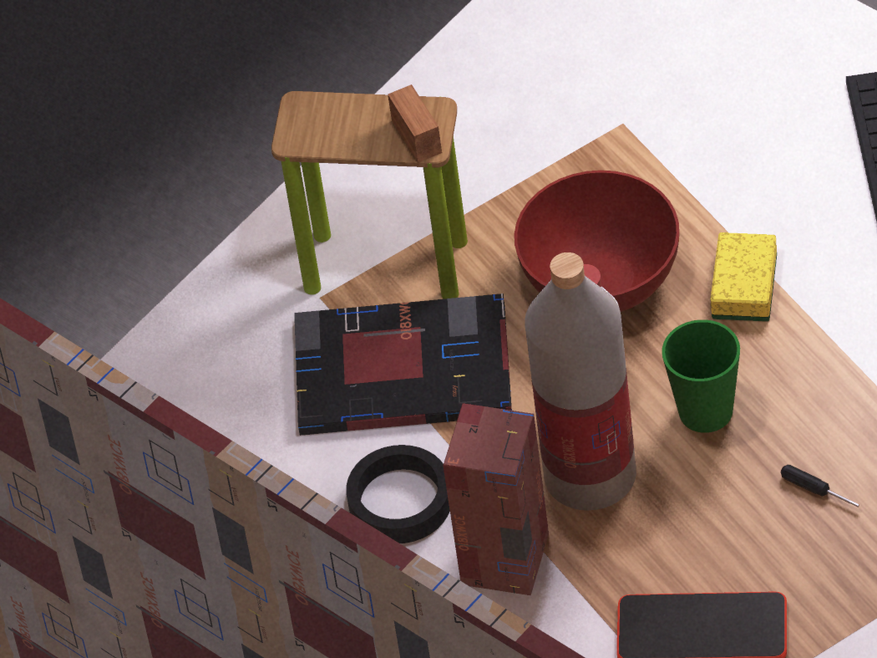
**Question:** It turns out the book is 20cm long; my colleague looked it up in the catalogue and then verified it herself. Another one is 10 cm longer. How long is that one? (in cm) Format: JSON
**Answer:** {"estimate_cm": 30}

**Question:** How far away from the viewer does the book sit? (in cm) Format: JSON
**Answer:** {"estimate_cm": 466}

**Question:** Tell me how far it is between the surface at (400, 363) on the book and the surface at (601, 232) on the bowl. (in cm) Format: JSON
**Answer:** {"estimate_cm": 24}

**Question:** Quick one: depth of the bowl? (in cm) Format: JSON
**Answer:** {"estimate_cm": 474}

